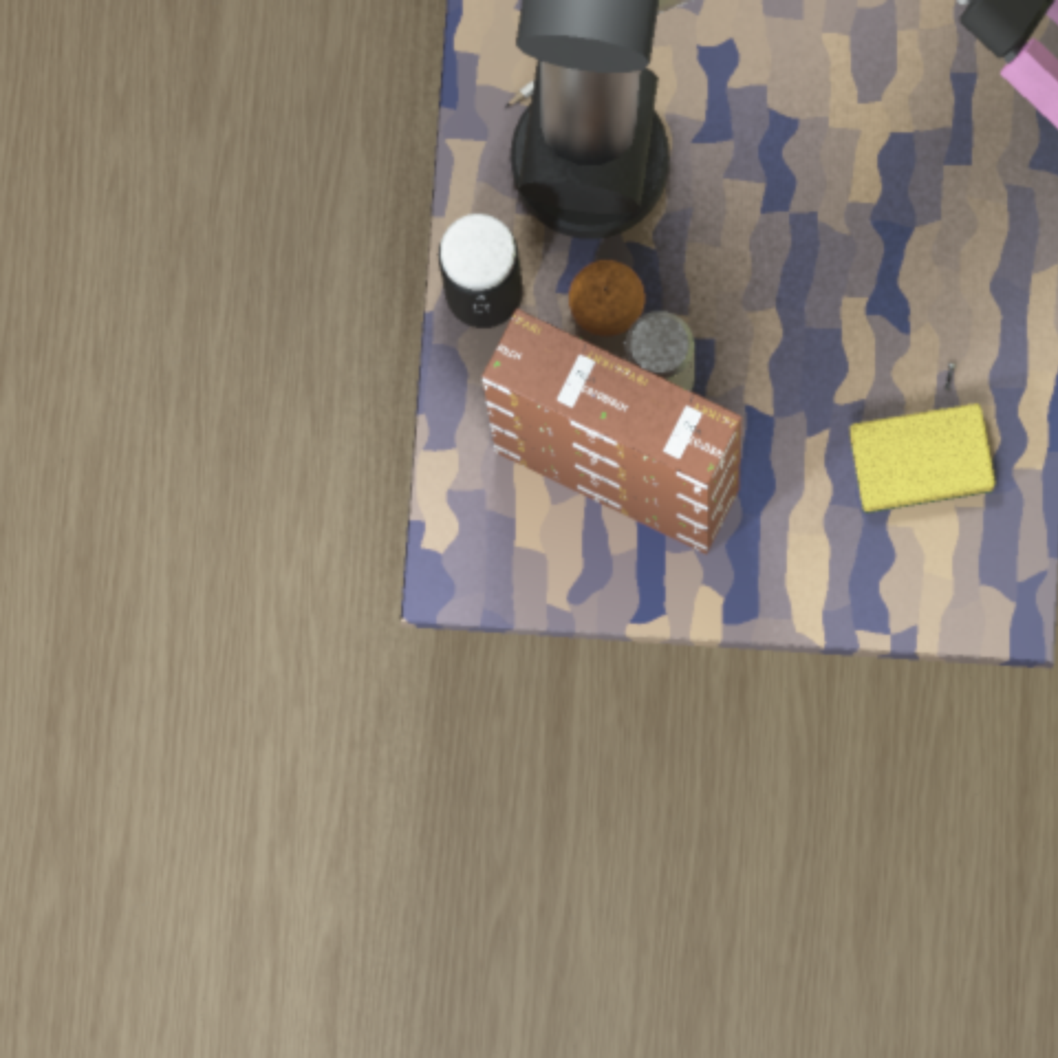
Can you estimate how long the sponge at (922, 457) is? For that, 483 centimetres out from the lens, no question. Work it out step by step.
Distance from the camera ~ 483.0 cm (given)
Opposite edges: (855, 469), (985, 447)
Size in pixels = sqrt((985 - 855)**2 + (469 - 447)**2) = 132 px
Focal length ~ 6150 px
Actual size = distance from the camera * size in pixels / focal length = 483.0 * 132 / 6150 = 10.4 cm
